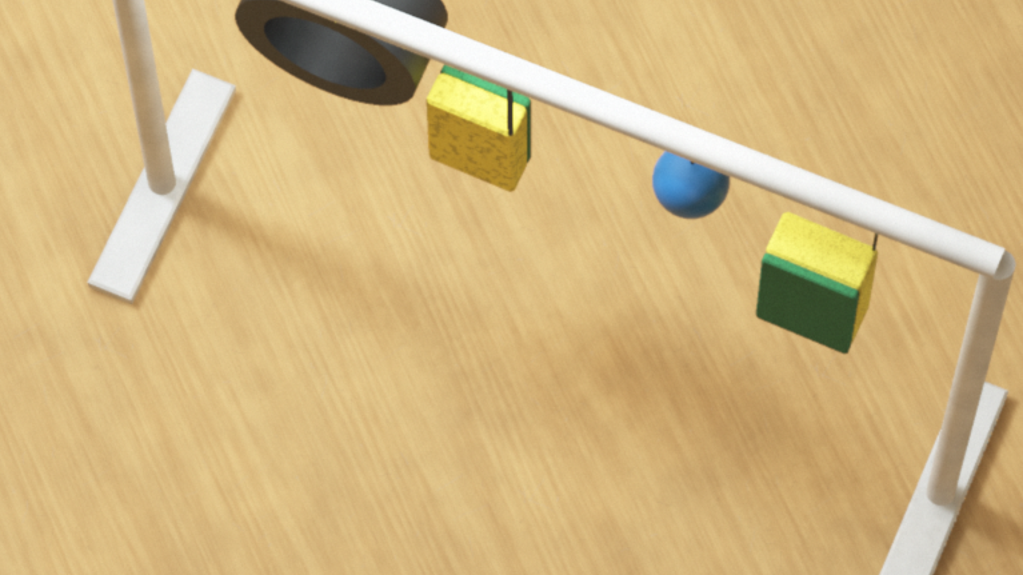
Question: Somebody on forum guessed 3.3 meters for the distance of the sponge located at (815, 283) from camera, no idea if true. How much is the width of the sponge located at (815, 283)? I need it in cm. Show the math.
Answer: Distance from the camera ≈ 262.9 cm
Endpoints: (761, 260), (868, 304)
Span in the image = √((868 − 761)² + (304 − 260)²) = 116 px
Focal length ≈ 4720 px
True span = distance from the camera × span in the image / focal length = 262.9 × 116 / 4720 = 6.5 cm
